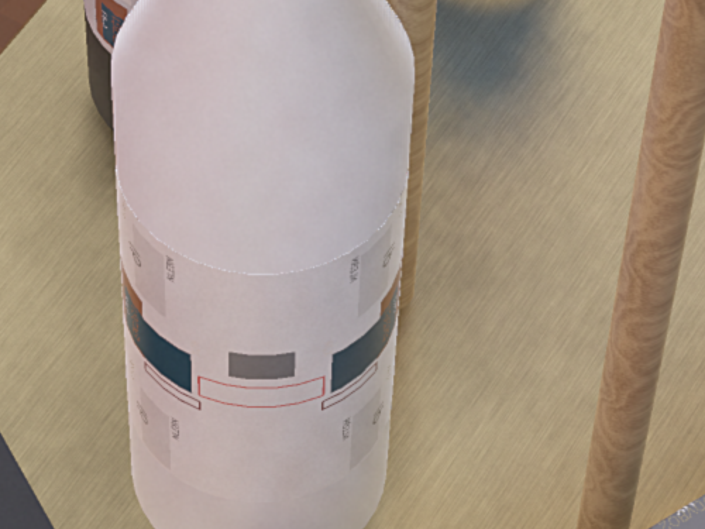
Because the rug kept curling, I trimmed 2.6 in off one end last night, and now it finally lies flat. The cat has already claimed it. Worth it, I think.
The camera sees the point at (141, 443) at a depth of 35.7 in.
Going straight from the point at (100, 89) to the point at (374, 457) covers 6.8 in.
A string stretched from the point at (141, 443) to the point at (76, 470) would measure 1.8 in.
